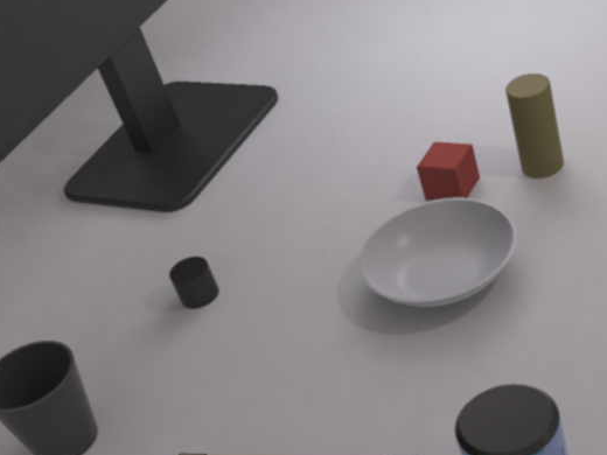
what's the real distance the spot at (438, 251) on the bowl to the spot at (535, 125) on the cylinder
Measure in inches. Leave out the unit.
5.6

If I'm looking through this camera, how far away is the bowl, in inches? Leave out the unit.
43

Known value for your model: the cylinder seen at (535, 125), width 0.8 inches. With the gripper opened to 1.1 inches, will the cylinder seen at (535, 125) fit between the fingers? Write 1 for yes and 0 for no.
1

